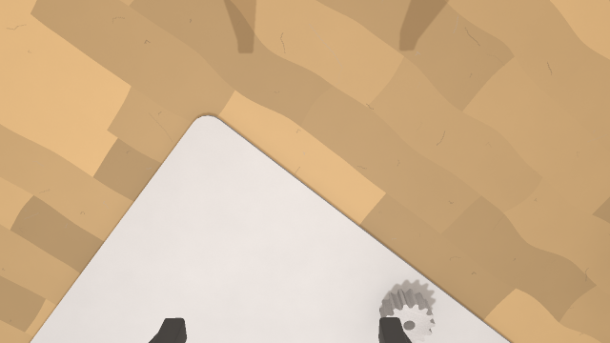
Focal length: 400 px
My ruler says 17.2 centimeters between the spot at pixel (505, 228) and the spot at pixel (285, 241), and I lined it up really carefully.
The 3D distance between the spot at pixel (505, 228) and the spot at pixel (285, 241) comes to 17.2 centimeters.
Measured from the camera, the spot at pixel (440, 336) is 34.8 centimeters away.
